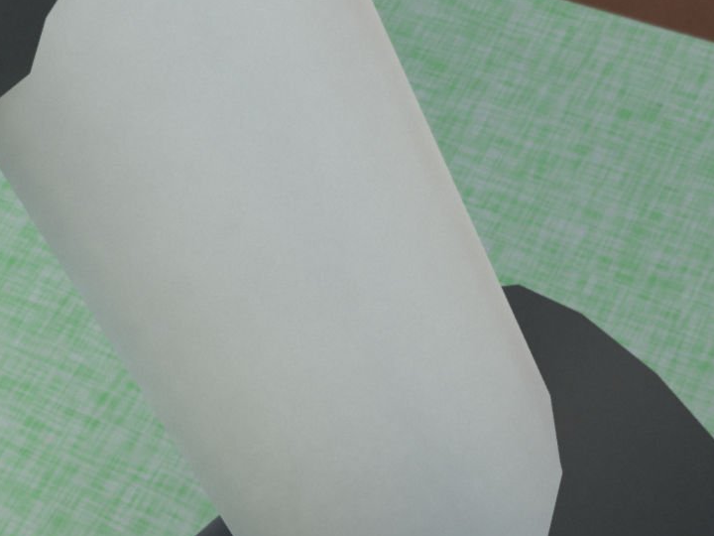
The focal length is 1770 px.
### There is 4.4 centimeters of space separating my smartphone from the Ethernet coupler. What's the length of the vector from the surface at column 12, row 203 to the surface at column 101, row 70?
about 35.8 centimeters

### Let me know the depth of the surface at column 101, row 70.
about 26 centimeters

